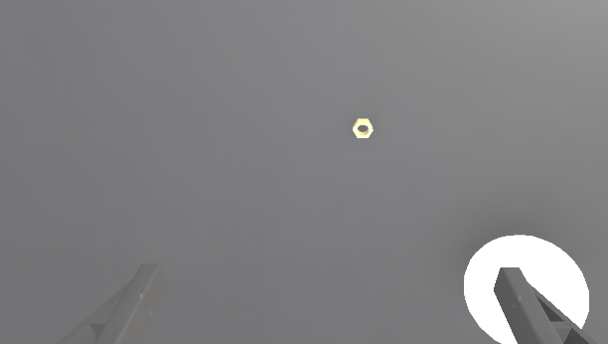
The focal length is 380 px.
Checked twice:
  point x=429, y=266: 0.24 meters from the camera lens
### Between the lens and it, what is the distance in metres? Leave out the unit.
0.24

